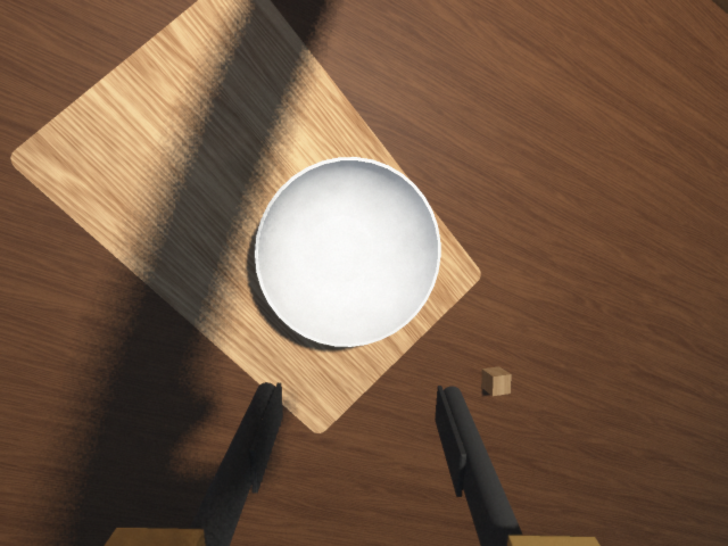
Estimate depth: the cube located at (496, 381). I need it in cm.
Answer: 49.8 cm
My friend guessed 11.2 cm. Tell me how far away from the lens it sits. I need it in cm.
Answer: 49.8 cm
